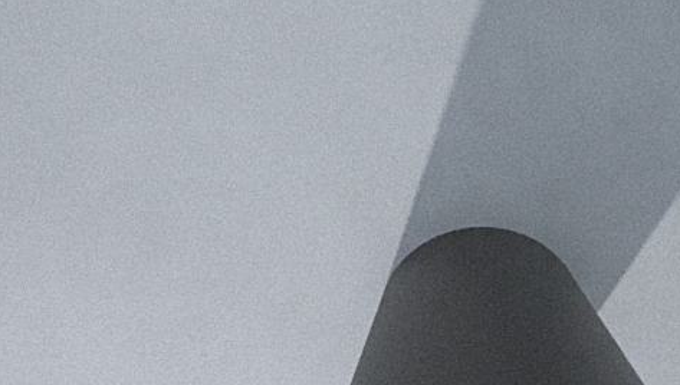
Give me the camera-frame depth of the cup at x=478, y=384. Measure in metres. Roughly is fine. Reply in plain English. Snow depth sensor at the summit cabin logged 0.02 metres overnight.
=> About 0.14 metres from the camera.
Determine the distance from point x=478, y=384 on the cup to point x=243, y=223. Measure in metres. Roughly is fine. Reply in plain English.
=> Around 0.11 metres, point to point.
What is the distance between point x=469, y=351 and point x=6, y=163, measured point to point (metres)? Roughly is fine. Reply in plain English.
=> That's roughly 0.14 metres.
